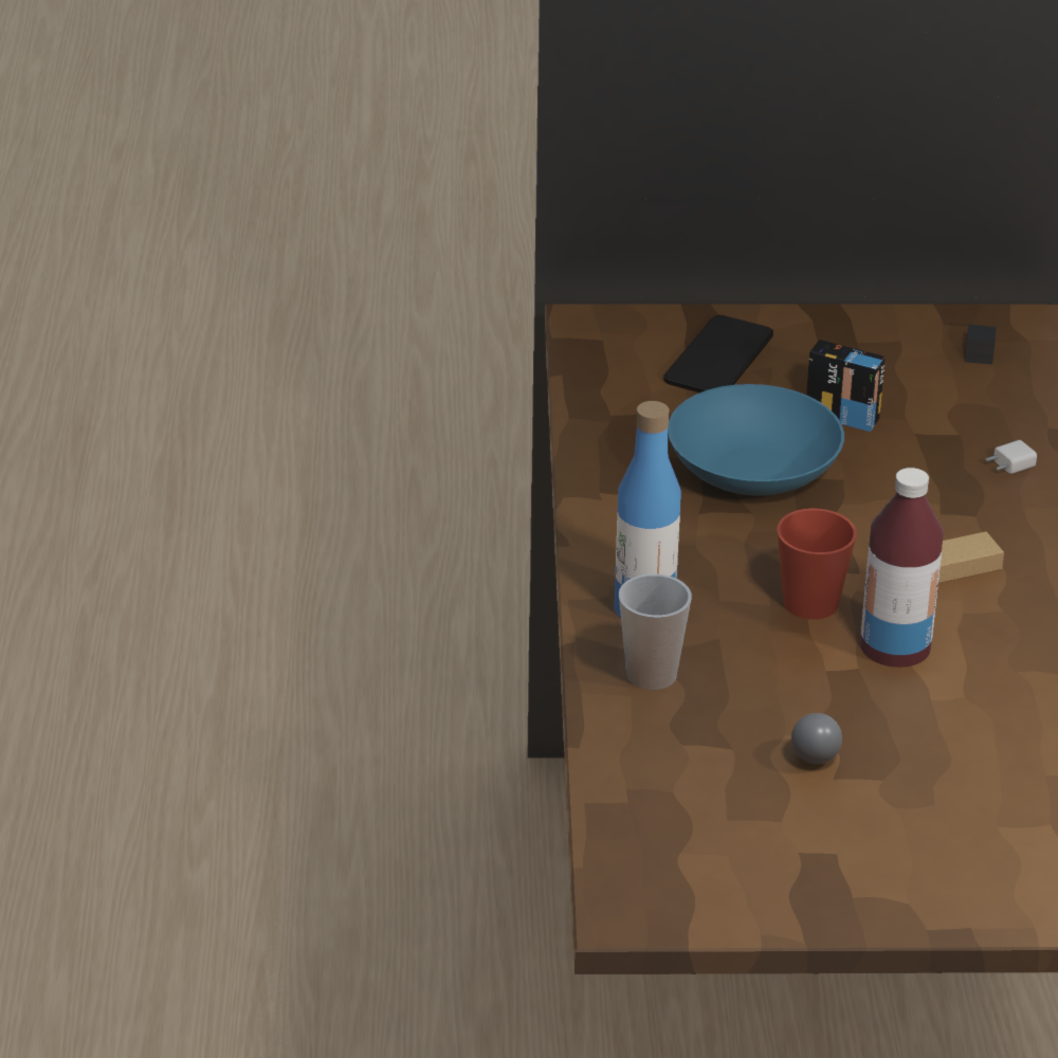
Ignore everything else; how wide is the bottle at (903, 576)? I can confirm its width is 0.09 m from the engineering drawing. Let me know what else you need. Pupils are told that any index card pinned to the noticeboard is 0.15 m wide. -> 0.09 m
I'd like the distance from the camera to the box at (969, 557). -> 4.19 m
